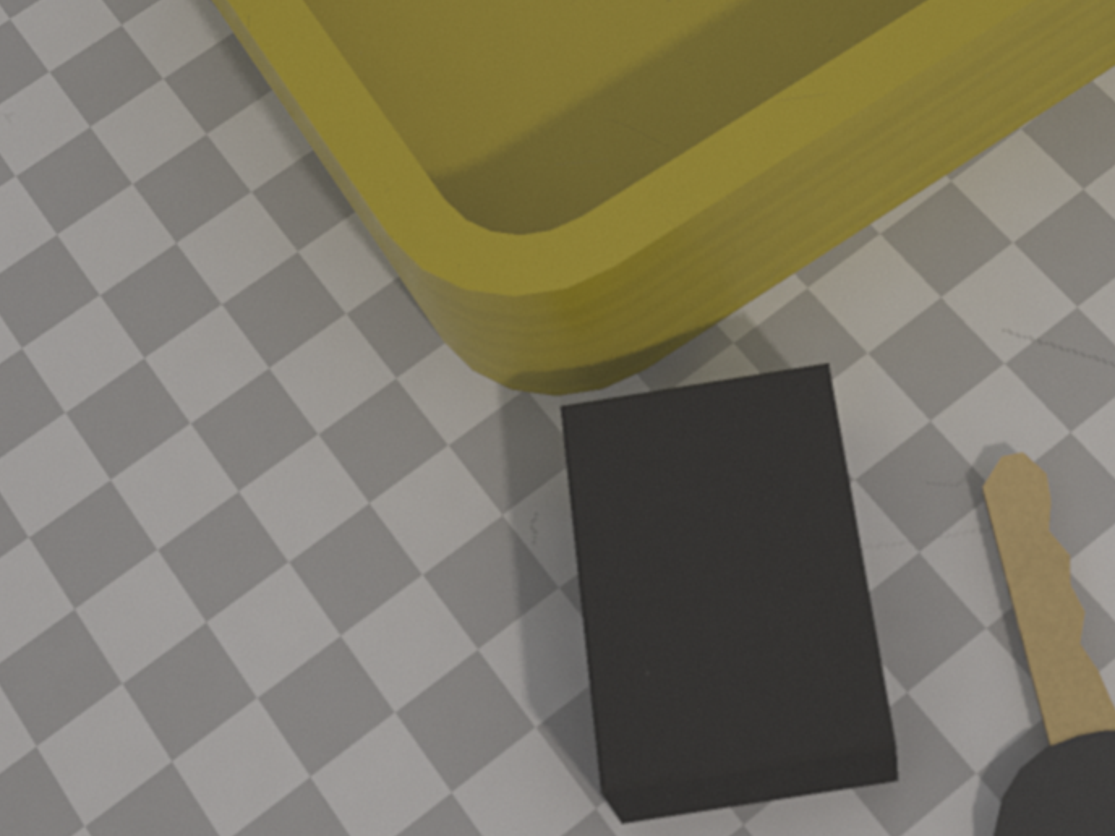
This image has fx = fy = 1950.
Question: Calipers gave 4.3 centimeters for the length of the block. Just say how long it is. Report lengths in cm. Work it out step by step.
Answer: Actual size = 4.3 cm (your figure)
Answer: 4.3 cm
